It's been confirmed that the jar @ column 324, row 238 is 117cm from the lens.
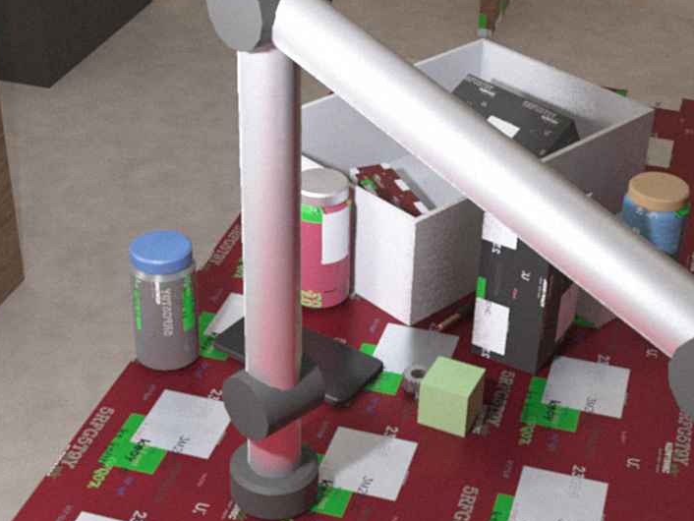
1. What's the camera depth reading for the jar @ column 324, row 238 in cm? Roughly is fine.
117cm
